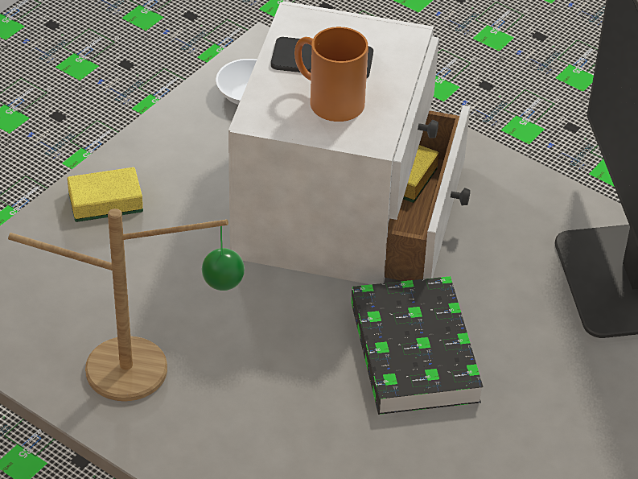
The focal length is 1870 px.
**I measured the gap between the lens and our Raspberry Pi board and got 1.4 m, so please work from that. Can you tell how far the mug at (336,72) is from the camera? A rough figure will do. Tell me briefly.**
2.6 m or so.

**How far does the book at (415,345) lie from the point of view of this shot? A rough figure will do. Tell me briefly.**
2.7 m, roughly.

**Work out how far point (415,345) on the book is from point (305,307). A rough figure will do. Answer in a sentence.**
The distance is about 0.2 m.

